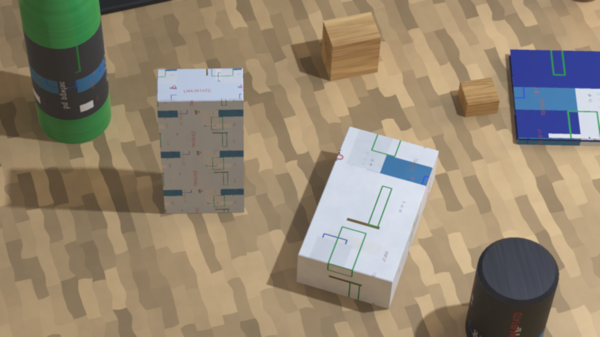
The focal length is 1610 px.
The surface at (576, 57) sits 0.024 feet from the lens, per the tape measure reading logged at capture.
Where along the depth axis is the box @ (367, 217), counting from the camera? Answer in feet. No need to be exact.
It's 5 feet away.
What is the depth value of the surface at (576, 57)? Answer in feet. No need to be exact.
It looks closer to 6 feet, so I'd double-check that 0.024 feet.
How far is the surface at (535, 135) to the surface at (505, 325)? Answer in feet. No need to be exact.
Around 1 foot.
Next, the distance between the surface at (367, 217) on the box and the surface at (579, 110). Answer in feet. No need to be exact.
It's about 1 foot.
